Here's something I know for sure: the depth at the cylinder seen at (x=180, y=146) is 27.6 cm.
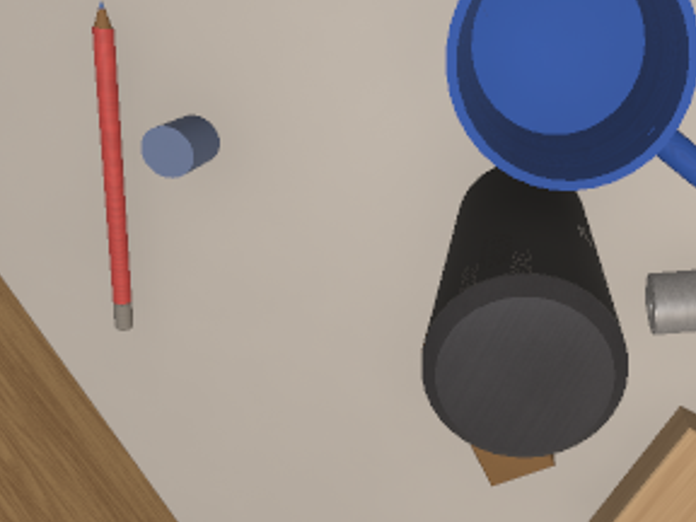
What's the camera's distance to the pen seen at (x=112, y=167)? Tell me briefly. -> 30.5 cm from the camera.
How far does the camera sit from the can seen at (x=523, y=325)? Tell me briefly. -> 16 cm from the camera.
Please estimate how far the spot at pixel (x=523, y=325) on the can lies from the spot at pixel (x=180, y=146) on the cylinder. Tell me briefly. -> Straight line: 15.9 cm.
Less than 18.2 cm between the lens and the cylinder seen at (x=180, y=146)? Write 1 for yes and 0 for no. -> 0
